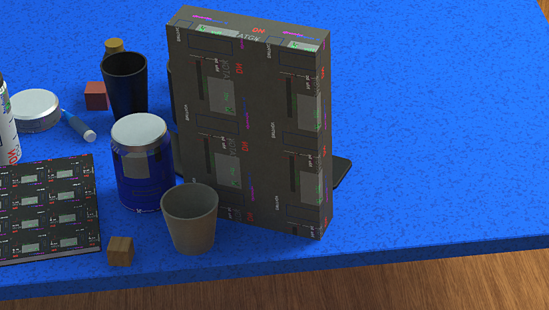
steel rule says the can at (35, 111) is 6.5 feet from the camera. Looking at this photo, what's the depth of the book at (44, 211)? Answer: That's 5.9 feet.
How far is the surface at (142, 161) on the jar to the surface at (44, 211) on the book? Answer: 0.6 feet
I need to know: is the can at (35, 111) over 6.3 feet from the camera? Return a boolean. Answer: true
